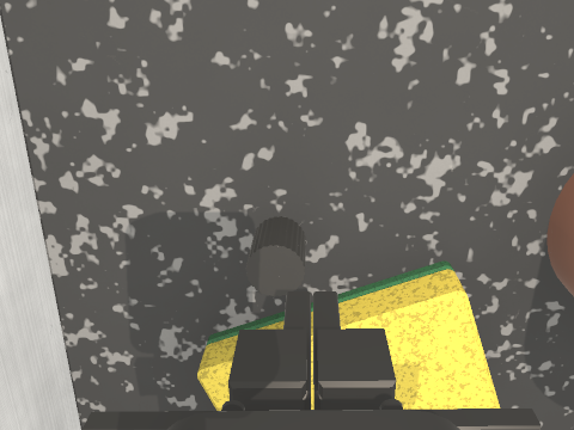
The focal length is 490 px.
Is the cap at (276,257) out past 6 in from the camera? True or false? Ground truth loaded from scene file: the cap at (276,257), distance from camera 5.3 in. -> false
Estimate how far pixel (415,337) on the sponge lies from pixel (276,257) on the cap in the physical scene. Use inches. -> 1.9 in
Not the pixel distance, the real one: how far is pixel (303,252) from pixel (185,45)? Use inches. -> 2.5 in
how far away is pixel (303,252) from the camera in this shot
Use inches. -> 5.5 in
